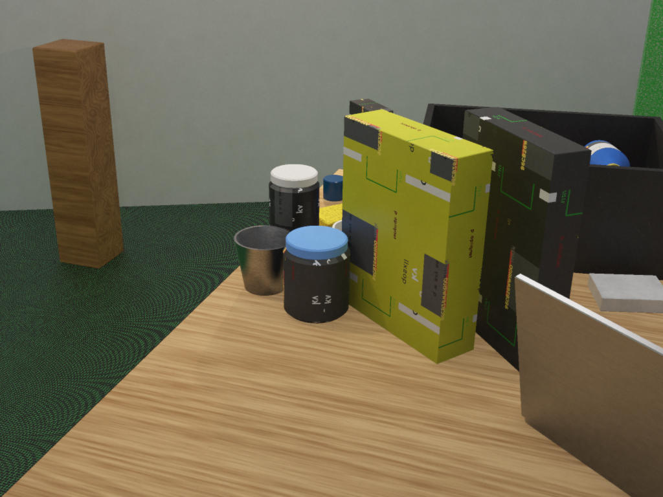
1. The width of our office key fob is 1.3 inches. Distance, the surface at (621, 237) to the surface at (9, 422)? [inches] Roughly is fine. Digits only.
73
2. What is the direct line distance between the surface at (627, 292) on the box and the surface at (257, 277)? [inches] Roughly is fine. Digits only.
20
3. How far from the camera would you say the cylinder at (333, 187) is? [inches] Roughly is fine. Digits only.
60
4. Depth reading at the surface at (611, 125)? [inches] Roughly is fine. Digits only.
58
